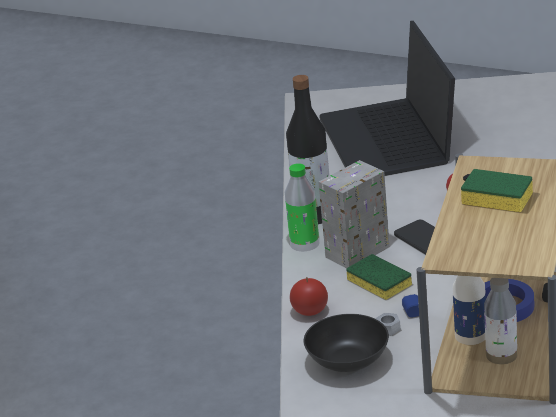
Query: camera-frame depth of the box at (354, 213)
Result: Roughly 305 centimetres
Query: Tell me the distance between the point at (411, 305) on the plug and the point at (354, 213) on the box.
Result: Roughly 22 centimetres
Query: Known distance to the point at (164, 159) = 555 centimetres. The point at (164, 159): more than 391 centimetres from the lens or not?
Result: Yep
